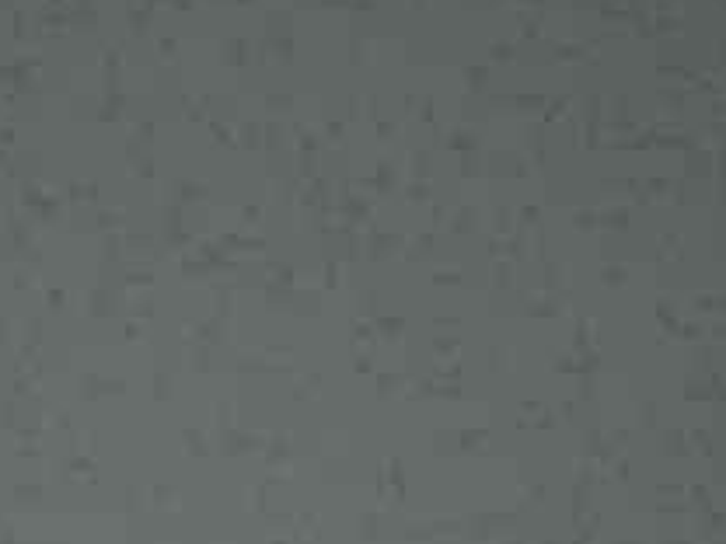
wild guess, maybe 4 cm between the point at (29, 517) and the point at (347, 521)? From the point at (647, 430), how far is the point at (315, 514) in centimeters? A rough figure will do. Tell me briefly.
Somewhere around 6 cm.
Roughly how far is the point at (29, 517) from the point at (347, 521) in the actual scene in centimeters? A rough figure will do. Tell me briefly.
Straight line: 5 cm.
